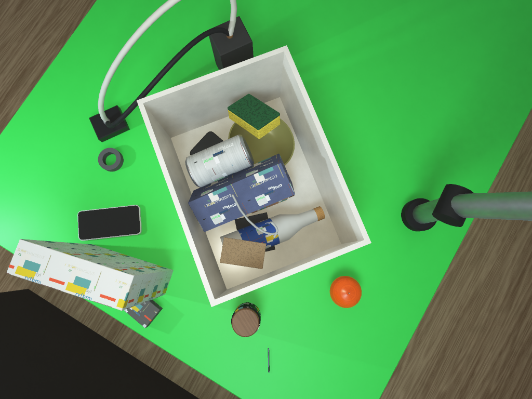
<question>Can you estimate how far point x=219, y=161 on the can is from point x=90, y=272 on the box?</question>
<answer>29.6 cm</answer>
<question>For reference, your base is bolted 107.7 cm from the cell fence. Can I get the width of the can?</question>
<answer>6.4 cm</answer>
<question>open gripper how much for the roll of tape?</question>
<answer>6 cm</answer>
